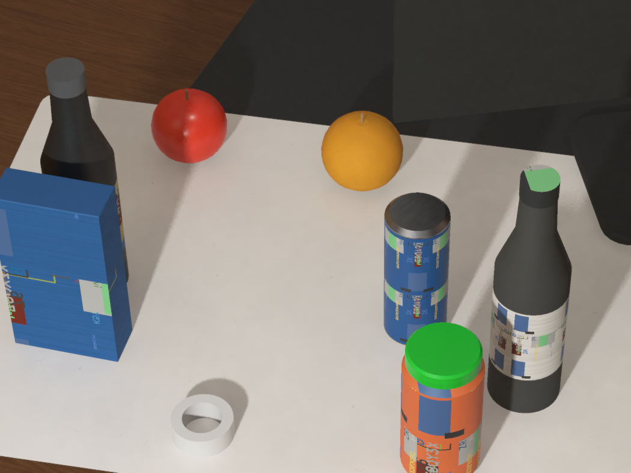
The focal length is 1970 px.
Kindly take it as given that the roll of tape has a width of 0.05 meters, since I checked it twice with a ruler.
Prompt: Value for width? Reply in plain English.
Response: Based on your figure, 0.05 meters.

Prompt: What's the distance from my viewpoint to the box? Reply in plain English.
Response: That's 1.58 meters.

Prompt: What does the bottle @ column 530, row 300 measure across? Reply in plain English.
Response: 0.06 meters wide.

